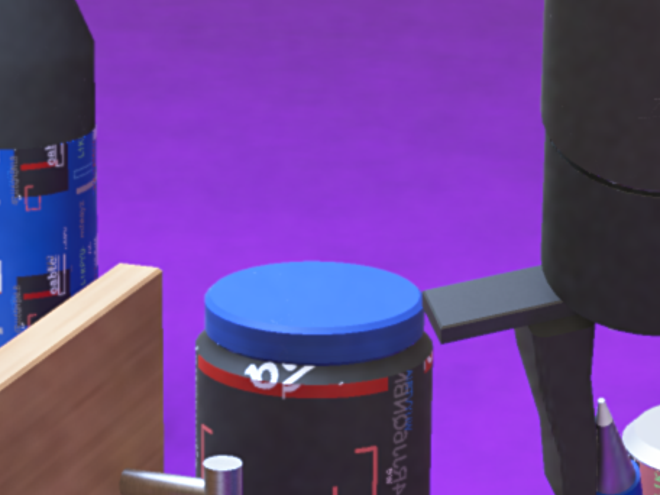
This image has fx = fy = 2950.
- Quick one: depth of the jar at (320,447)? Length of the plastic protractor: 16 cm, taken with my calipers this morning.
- About 107 cm.
